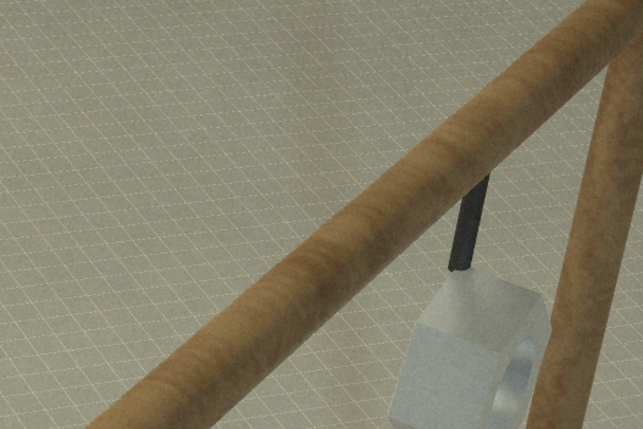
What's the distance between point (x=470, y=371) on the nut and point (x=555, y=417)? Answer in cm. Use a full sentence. The 3D distance between point (x=470, y=371) on the nut and point (x=555, y=417) comes to 9.8 cm.
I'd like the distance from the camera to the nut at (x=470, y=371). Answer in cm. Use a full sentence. The nut at (x=470, y=371) has a depth from the camera of 43 cm.
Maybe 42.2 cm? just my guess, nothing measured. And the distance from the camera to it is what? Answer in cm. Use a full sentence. The distance from the camera to the nut at (x=470, y=371) is 43 cm.
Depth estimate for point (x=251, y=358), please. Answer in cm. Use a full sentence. The camera is separated from point (x=251, y=358) by 36.2 cm.
